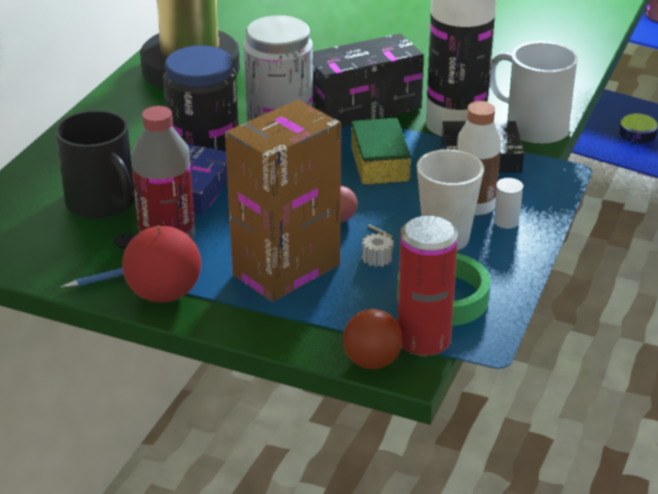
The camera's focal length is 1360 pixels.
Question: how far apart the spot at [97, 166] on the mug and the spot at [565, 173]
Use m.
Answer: 0.54

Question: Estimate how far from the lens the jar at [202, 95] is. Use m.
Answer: 1.56

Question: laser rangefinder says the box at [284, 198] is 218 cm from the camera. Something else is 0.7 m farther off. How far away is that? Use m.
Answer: 2.88

